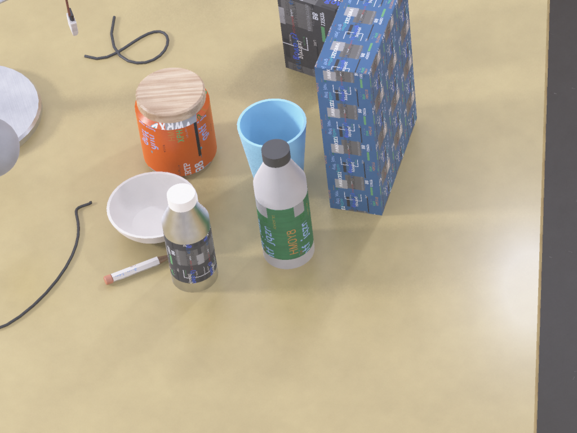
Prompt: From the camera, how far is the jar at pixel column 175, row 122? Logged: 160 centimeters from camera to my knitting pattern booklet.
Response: The distance between the lens and the jar at pixel column 175, row 122 is 287 centimeters.

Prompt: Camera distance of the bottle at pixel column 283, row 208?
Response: The distance from the camera to the bottle at pixel column 283, row 208 is 276 centimeters.

